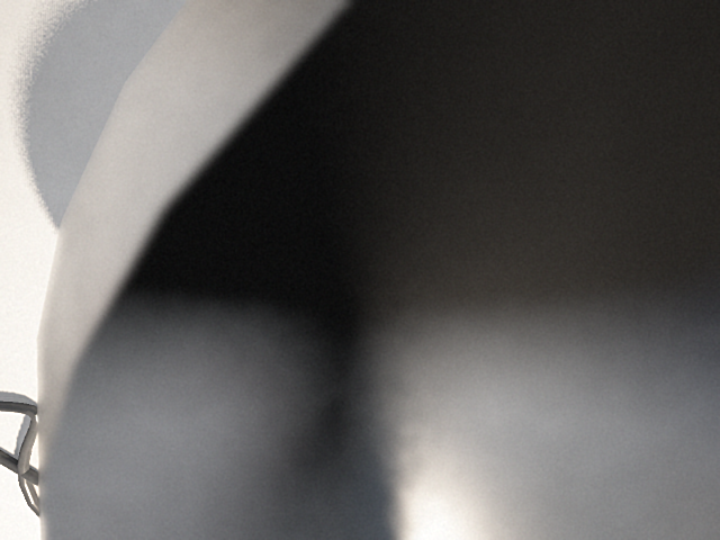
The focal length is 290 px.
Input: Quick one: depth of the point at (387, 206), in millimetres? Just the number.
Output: 5
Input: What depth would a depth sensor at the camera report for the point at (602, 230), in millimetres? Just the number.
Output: 5
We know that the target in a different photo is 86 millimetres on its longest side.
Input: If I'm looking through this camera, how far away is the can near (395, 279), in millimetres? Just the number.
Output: 5
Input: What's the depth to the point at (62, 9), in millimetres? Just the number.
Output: 112
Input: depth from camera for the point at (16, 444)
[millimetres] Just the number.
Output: 184
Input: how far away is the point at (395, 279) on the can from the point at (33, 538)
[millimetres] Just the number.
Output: 374
